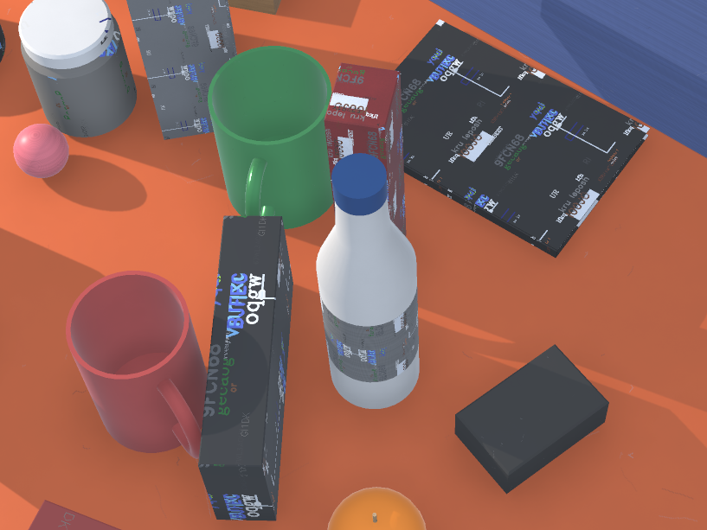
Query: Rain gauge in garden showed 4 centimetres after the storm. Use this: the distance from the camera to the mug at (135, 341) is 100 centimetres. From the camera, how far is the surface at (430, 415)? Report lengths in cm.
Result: Depth: 99 centimetres.
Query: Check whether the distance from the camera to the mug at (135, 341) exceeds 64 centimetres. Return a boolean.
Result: True
